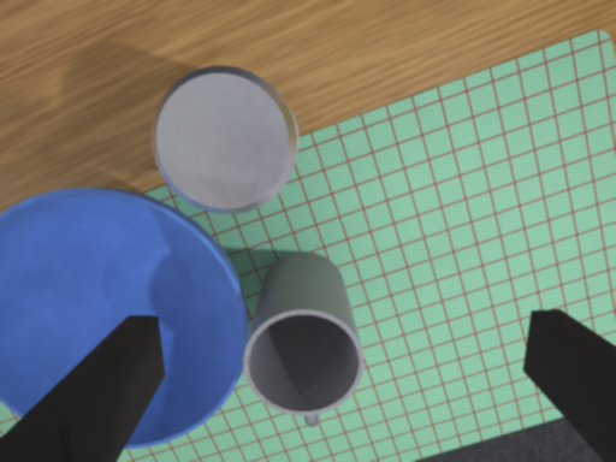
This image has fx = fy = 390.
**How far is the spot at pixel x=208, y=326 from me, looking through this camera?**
32.5 centimeters

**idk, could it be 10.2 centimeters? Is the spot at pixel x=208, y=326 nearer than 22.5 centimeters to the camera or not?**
no

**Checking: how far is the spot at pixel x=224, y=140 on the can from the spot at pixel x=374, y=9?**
17 centimeters

